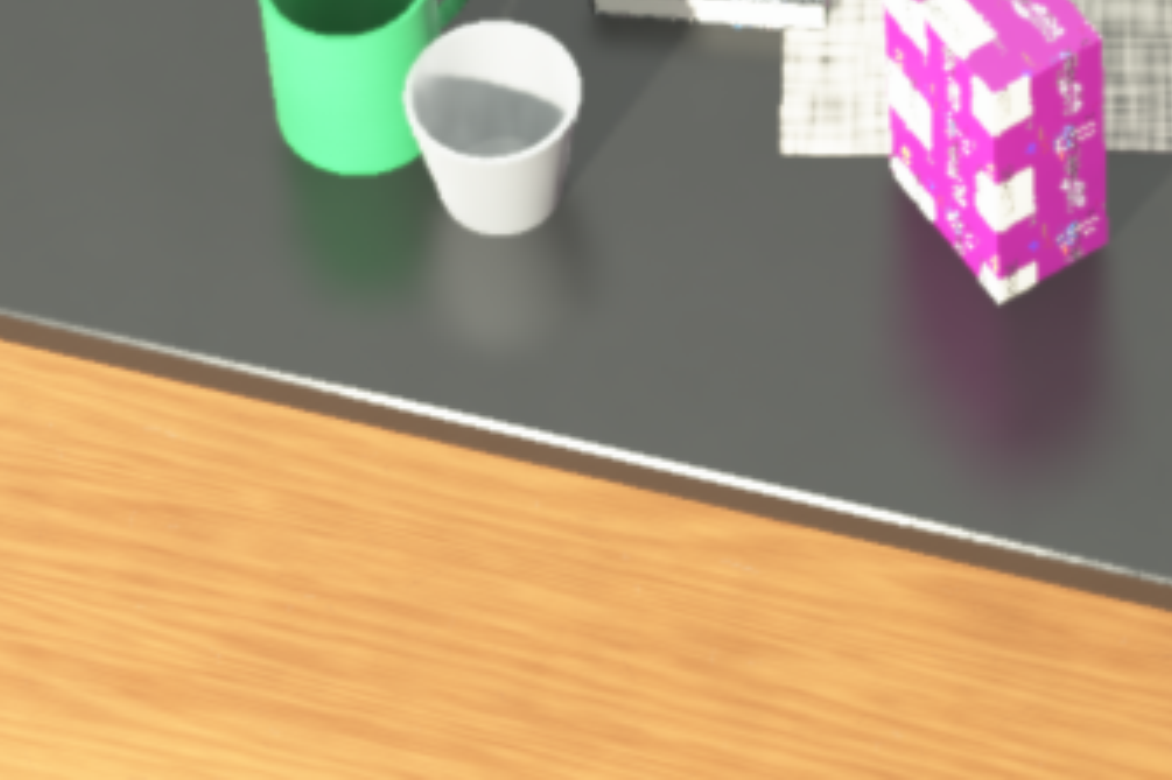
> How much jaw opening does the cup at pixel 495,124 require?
0.08 m.
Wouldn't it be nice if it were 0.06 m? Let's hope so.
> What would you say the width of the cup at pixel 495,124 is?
0.08 m.
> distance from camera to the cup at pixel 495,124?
4.35 m.
